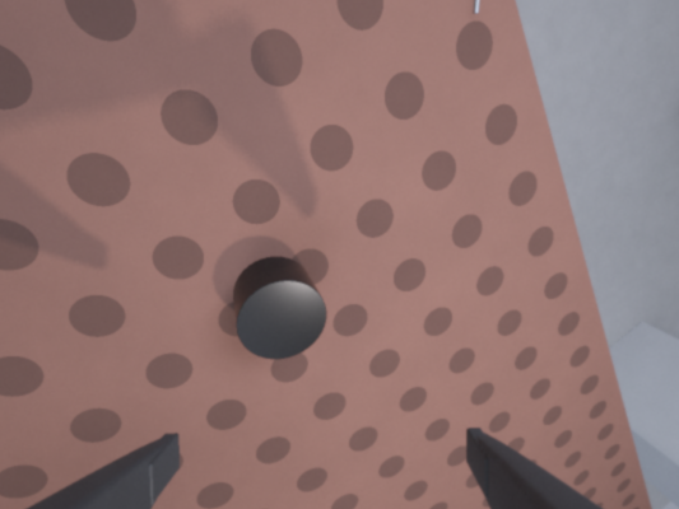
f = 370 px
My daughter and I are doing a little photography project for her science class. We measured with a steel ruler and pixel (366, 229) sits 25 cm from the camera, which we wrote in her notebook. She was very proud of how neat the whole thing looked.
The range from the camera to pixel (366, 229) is 25 cm.
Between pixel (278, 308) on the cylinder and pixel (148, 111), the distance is 12 cm.
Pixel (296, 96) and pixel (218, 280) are 12 cm apart.
